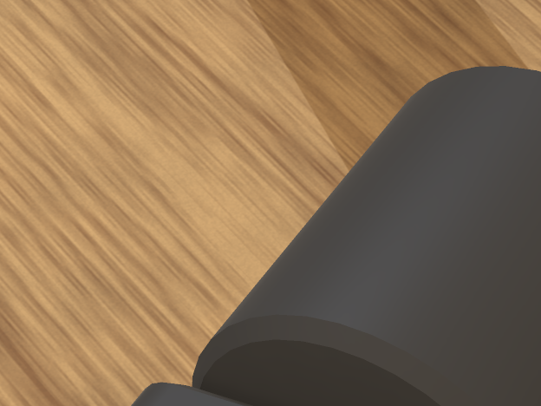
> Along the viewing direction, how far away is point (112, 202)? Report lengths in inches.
24 inches
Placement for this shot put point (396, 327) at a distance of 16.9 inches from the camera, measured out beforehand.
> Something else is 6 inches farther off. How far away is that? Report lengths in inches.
22.9 inches
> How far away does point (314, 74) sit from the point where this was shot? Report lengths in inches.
24.9 inches
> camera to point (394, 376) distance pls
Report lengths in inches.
16.8 inches
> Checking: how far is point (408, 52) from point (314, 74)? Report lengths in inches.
0.9 inches
